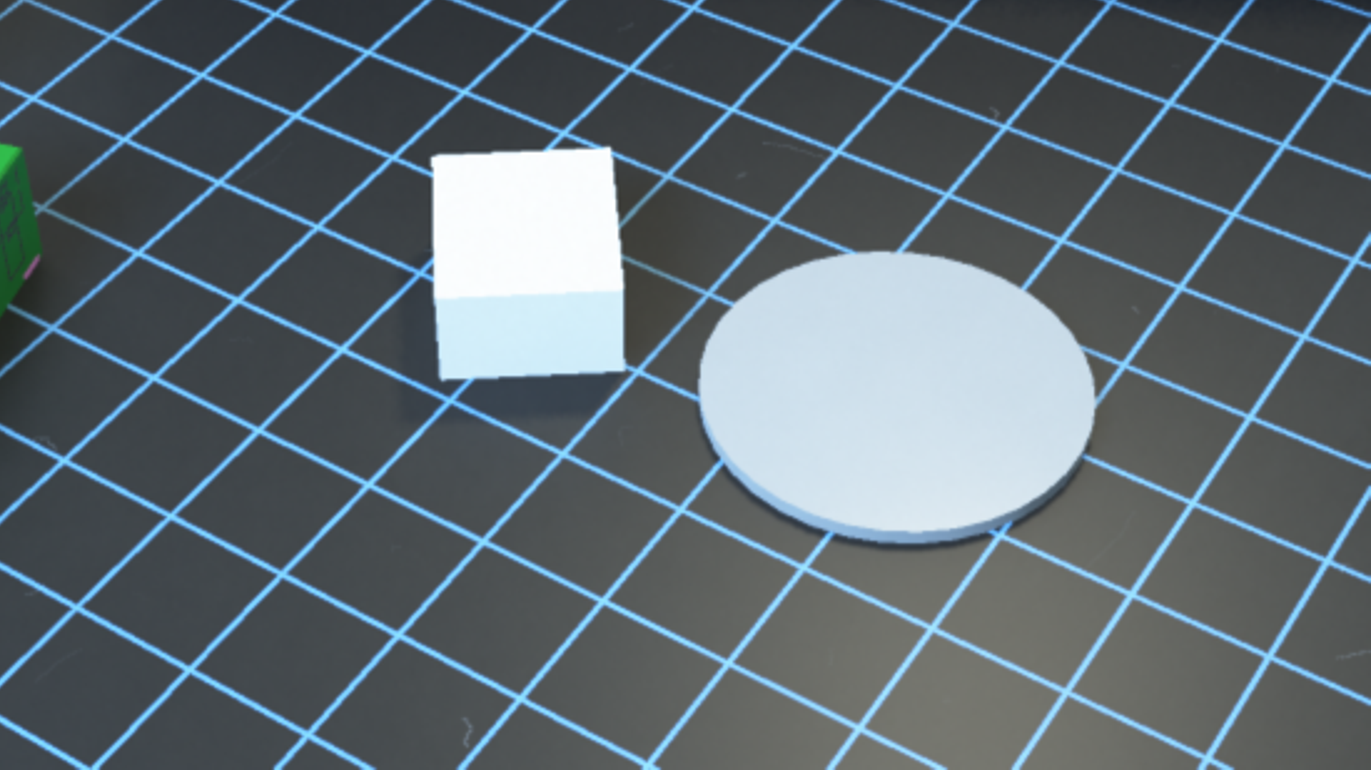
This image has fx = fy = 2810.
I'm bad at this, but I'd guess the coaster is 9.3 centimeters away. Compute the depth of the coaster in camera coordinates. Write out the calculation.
Real span ≈ 9.5 cm
Edges: (701, 397), (1093, 397)
Span in pixels = 1093 − 701 = 392 px
Depth = focal length × real span / span in pixels = 2810 × 9.5 / 392 = 68.1 cm
